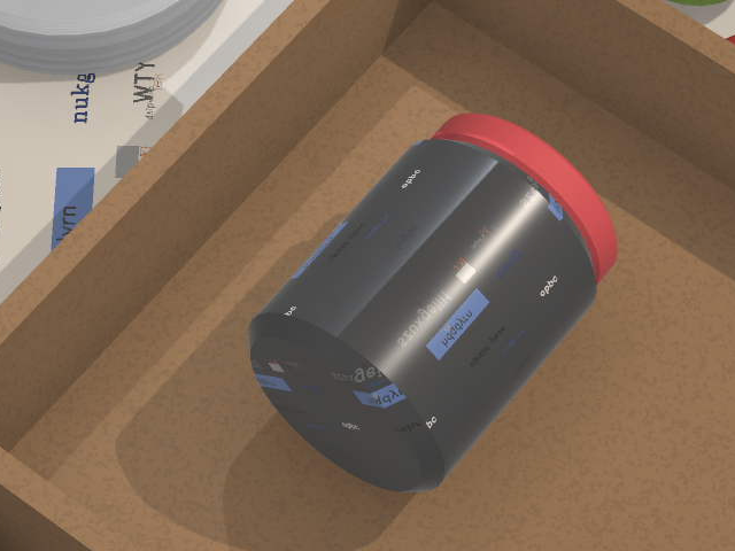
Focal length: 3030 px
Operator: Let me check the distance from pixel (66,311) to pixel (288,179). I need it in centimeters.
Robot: 12.7
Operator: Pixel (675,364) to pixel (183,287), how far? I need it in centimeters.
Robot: 18.7
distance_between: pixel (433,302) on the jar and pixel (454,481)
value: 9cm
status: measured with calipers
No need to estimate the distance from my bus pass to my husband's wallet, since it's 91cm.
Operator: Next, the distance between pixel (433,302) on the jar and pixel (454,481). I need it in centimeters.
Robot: 9
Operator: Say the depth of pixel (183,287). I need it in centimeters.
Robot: 114
